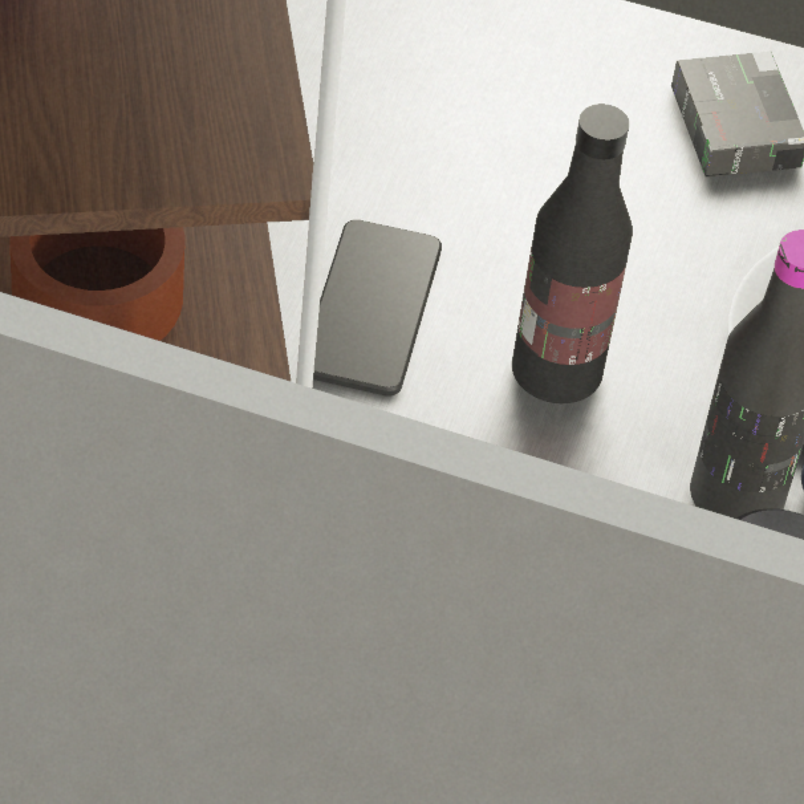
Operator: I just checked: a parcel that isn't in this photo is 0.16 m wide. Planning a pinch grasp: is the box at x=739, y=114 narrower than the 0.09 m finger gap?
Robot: yes
